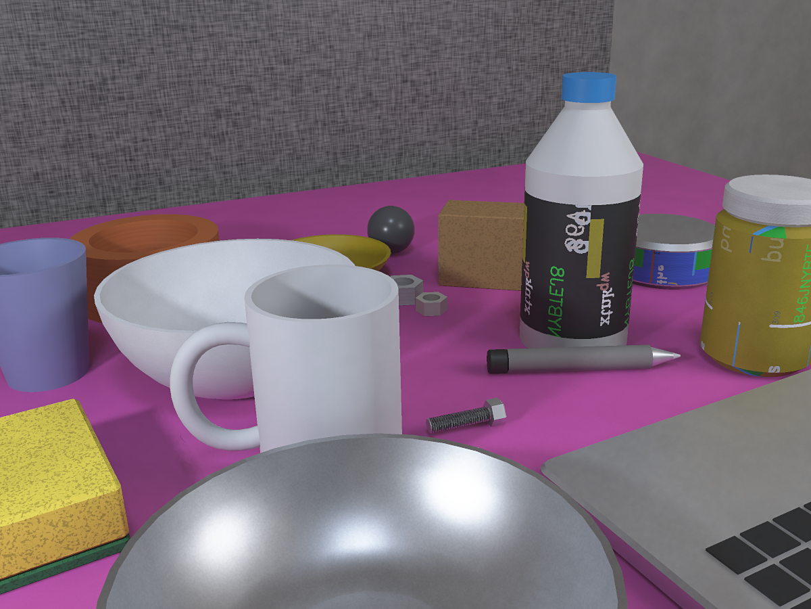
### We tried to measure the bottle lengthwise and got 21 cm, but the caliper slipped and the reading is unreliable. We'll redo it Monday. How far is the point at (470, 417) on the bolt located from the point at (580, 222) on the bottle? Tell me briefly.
Roughly 13.1 cm.

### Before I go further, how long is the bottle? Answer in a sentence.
I make the bottle about 16 cm.

